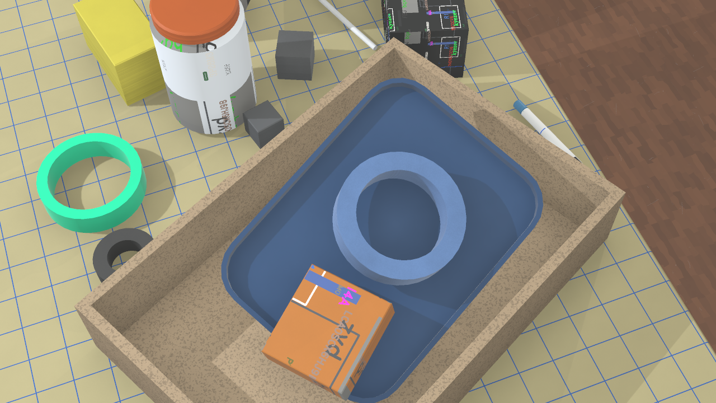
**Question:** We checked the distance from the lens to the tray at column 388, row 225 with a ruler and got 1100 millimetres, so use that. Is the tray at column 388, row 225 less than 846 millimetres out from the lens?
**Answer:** nope

